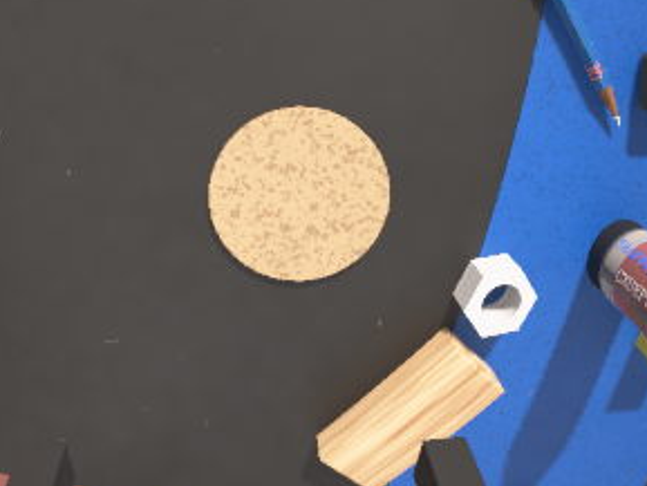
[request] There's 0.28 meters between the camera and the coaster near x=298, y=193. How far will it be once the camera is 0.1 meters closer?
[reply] 0.18 meters
